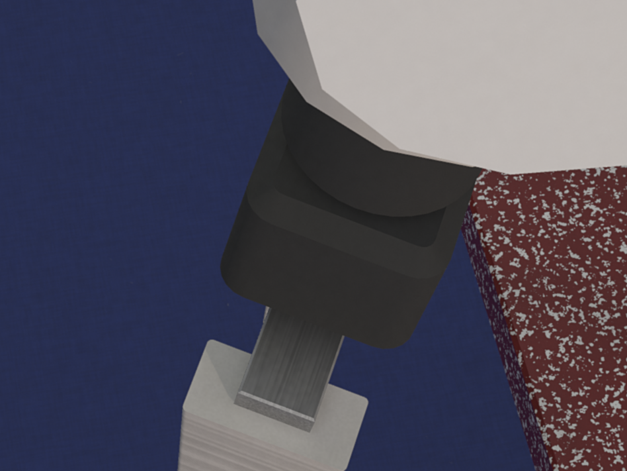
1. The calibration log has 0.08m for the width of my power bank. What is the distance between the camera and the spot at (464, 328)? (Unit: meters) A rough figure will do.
approximately 1.84m
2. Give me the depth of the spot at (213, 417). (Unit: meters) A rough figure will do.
approximately 0.48m
